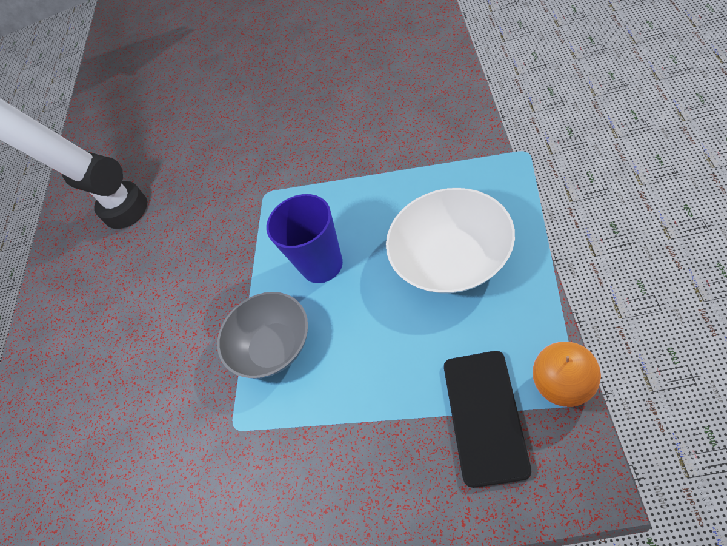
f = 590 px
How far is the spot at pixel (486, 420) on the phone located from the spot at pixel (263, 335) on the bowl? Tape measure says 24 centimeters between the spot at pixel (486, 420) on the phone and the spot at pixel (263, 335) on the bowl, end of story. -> 24 centimeters
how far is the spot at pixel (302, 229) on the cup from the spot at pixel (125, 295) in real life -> 23.2 centimeters
